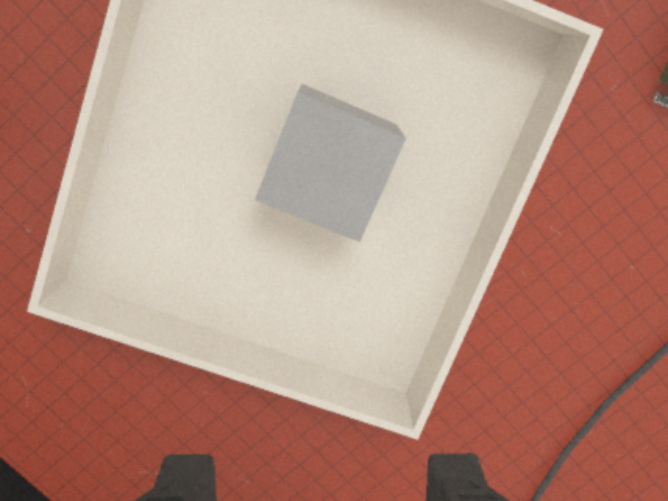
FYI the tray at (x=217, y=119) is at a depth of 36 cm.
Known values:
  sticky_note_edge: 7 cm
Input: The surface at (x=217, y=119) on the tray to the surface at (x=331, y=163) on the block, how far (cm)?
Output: 7.2 cm
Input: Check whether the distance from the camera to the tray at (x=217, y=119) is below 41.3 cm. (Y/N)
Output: Y
